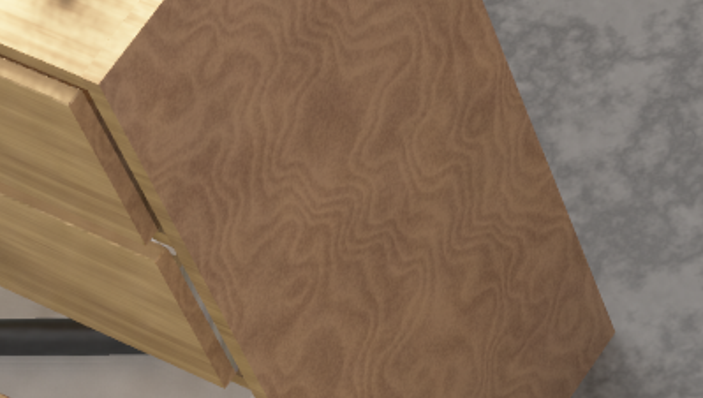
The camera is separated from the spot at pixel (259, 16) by 225 centimeters.
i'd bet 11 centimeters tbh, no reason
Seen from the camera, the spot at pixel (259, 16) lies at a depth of 225 centimeters.
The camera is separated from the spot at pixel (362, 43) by 234 centimeters.
